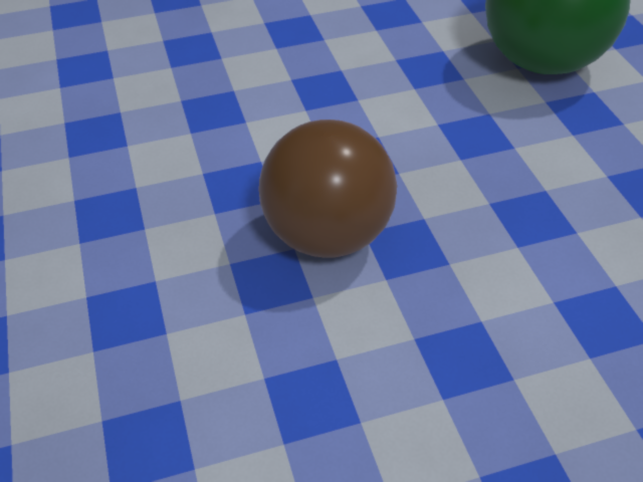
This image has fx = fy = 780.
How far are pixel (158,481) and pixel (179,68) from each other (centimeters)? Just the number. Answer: 17.1
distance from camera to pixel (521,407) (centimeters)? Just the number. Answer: 19.9
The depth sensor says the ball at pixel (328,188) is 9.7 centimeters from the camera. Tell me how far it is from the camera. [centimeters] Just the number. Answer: 9.7
